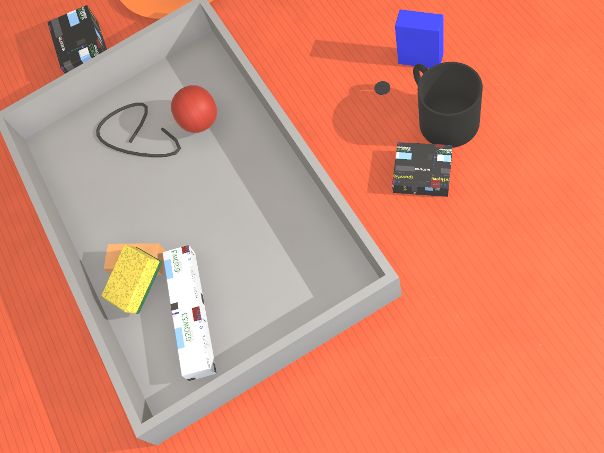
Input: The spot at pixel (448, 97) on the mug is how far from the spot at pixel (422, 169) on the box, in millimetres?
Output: The distance is about 145 millimeters.
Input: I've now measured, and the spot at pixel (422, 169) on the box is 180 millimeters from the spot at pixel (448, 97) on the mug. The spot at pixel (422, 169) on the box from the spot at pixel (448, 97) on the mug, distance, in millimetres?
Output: Straight line: 180 millimeters.
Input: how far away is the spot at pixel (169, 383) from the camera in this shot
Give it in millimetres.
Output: 1308 millimeters from the camera.
